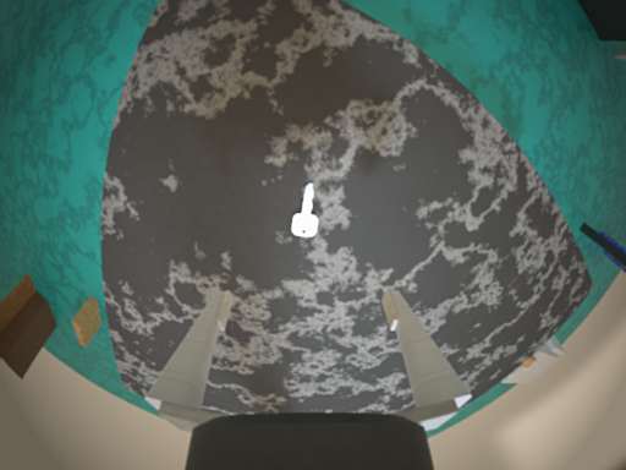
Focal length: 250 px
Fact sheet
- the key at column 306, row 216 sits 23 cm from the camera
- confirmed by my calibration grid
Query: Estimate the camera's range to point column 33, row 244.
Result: 133.9 cm.
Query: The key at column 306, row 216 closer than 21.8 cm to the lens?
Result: No.
